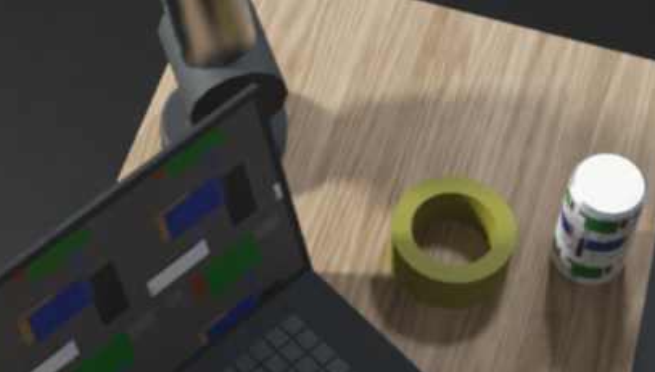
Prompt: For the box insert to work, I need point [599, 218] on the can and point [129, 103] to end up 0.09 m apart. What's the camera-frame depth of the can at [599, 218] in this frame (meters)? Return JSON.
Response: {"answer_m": 1.58}

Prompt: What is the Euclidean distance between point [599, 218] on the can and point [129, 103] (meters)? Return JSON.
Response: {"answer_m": 1.06}

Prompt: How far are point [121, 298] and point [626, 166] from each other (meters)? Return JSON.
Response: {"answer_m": 0.45}

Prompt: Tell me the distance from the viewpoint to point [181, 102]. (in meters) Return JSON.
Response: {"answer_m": 1.72}

